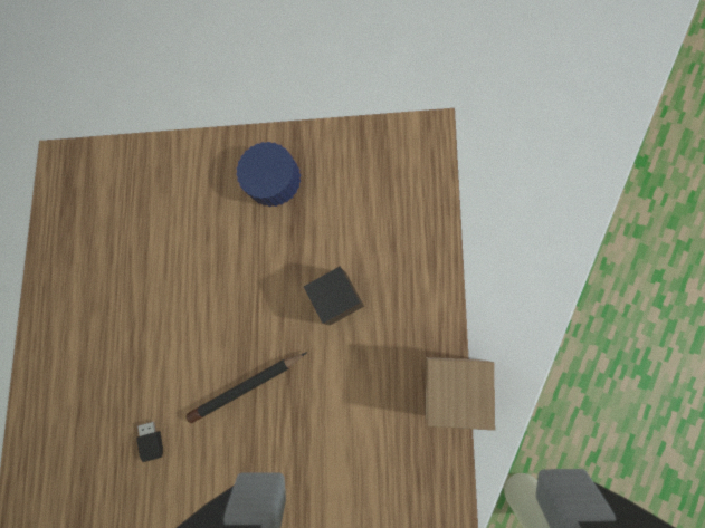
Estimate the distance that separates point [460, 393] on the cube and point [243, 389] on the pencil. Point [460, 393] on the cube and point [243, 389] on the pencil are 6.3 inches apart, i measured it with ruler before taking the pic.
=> 6.3 inches.
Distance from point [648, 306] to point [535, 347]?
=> 34.2 inches.
